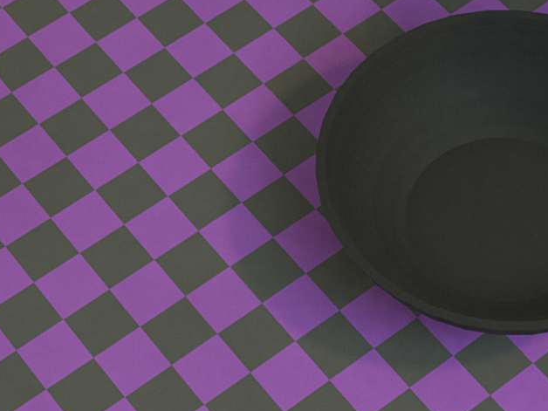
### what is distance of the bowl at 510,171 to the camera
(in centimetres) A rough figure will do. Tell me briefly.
55 cm from the camera.

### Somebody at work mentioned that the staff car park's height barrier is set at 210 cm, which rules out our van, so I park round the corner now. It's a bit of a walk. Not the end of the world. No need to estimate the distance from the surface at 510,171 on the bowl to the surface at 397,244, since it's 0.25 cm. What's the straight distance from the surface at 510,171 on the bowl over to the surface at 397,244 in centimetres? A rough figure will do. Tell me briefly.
Roughly 5 cm. The 0.25 cm figure must have the wrong number or unit.

